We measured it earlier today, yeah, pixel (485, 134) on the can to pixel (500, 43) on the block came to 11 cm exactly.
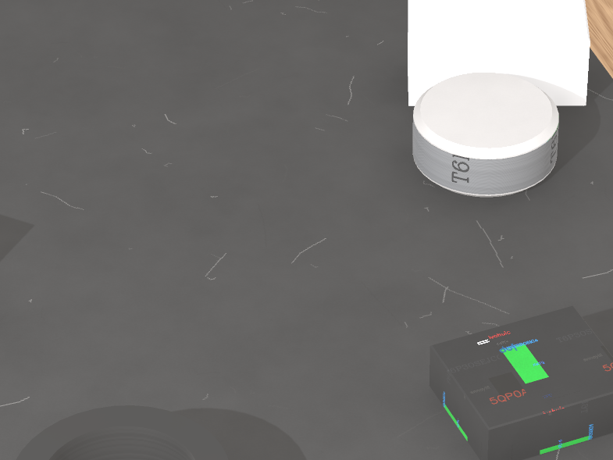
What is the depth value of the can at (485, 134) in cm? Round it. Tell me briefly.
208 cm from the camera.
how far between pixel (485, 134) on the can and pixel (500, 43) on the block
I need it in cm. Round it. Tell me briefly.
According to the information above, 11 cm.
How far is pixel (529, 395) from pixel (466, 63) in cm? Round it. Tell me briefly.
Straight line: 41 cm.
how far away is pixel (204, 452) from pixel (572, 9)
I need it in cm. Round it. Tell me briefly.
61 cm
